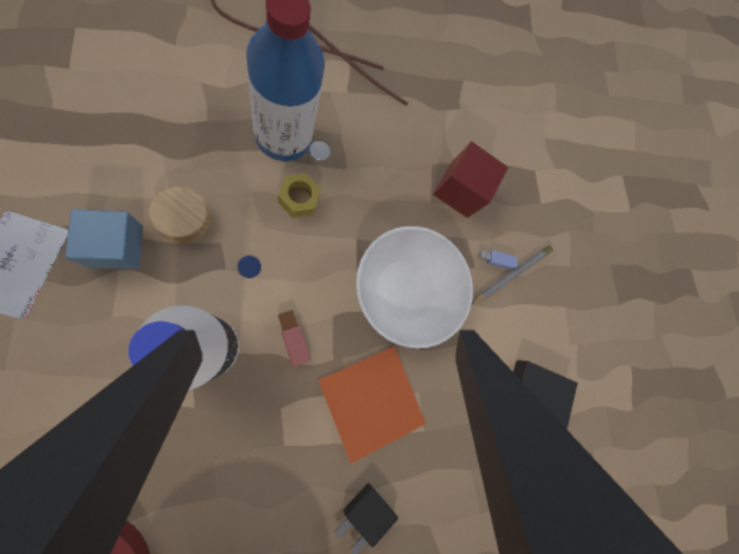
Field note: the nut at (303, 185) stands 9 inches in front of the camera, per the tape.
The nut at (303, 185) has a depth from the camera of 9 inches.
